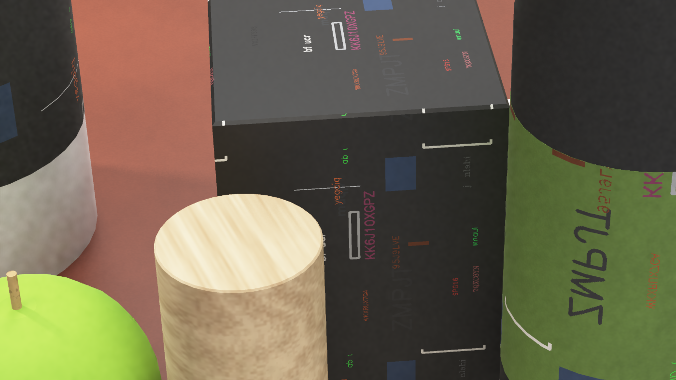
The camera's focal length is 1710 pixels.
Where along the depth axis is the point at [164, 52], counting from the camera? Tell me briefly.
The camera is 648mm from the point at [164, 52].
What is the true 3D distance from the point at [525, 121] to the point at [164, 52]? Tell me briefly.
They're about 291mm apart.
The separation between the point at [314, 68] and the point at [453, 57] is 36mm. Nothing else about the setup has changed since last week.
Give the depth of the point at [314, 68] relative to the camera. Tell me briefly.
Depth: 437mm.
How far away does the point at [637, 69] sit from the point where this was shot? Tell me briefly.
That's 351mm.
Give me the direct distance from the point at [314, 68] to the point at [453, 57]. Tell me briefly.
It comes to 36mm.
